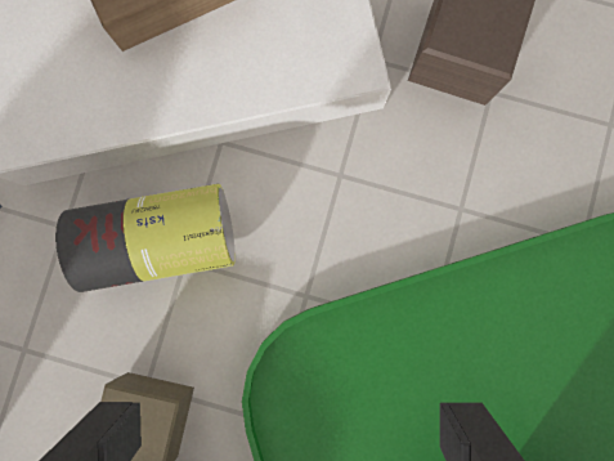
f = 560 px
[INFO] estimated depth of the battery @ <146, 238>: 20.3 cm
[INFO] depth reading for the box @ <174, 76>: 21.6 cm
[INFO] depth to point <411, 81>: 24 cm
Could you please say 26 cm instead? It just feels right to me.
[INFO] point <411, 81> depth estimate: 24 cm
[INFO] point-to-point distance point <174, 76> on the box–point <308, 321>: 11.1 cm
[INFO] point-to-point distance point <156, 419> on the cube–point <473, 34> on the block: 18.4 cm
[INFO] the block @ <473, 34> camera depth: 20.9 cm
